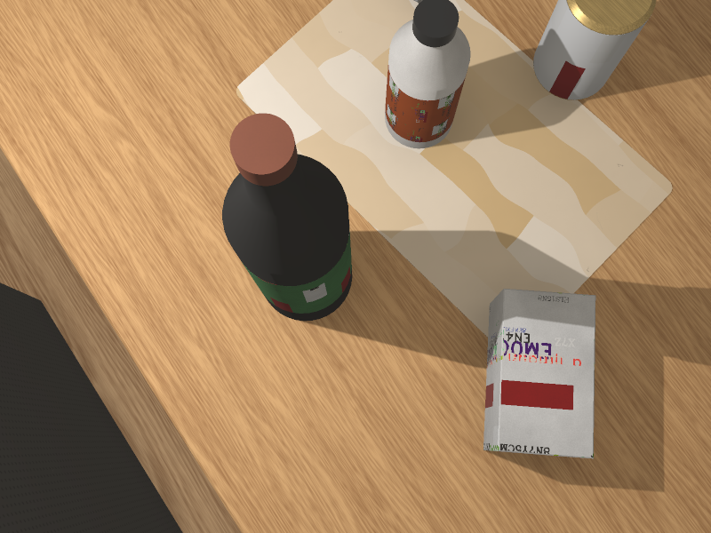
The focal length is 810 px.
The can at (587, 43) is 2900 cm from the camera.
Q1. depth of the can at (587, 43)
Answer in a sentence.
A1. Roughly 60.1 cm. The 2900 cm figure must have the wrong number or unit.

